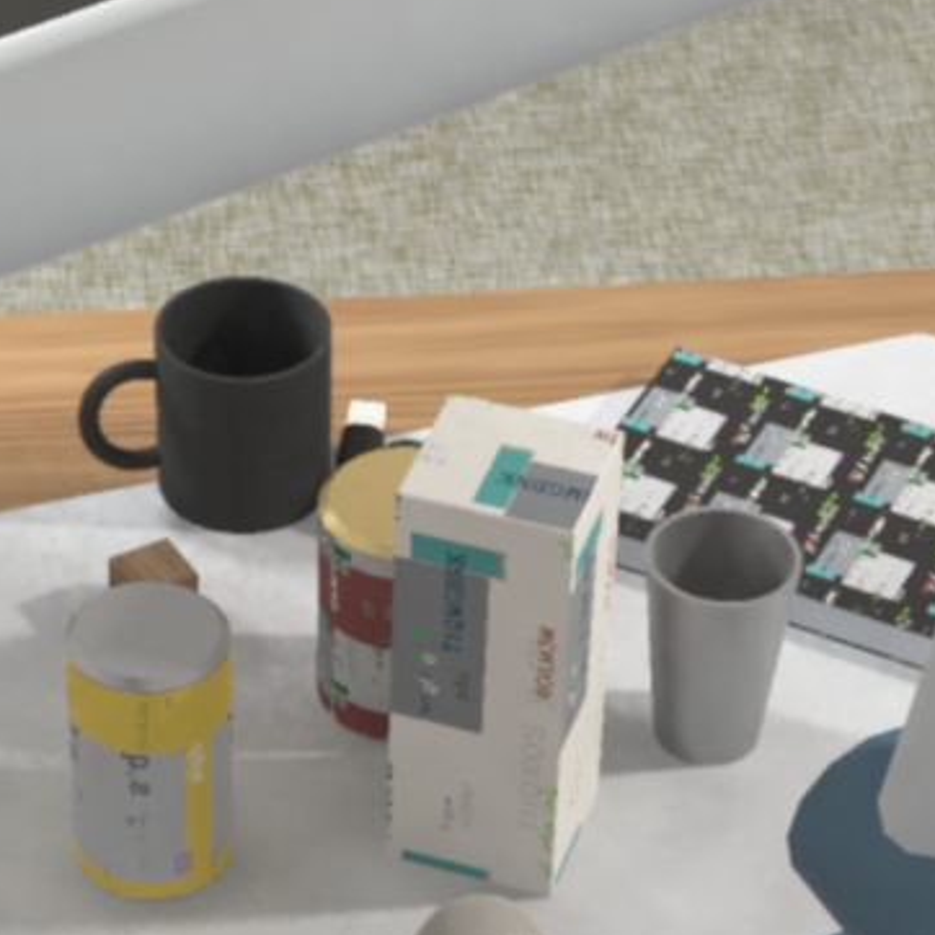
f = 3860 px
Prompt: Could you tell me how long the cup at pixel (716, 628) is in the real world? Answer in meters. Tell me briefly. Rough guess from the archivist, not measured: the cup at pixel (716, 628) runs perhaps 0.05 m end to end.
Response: The overall length of the cup at pixel (716, 628) works out to 0.11 m.

